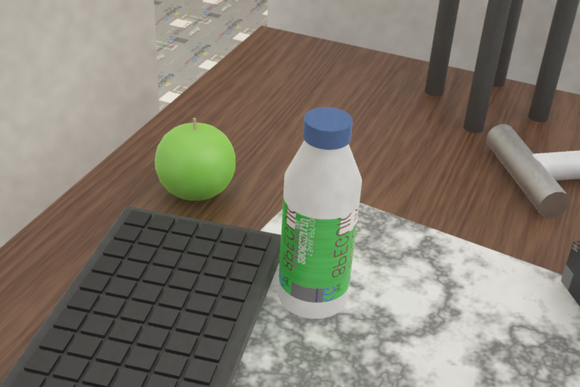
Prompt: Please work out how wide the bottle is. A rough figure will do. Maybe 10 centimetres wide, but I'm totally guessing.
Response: 5 centimetres.

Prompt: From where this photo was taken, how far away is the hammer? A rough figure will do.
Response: 68 centimetres.

